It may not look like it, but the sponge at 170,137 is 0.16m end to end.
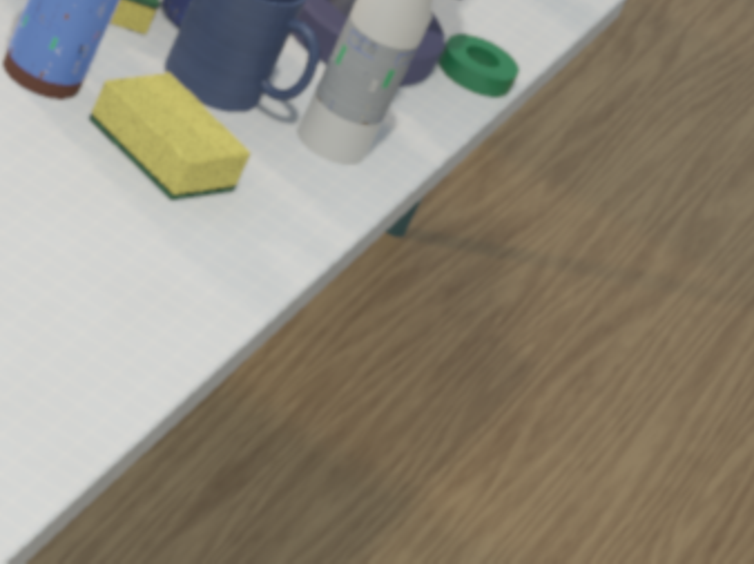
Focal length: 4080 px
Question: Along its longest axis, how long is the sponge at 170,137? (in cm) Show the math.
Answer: Physical size = 16.0 cm (from the question)
So the length is 16.0 cm.
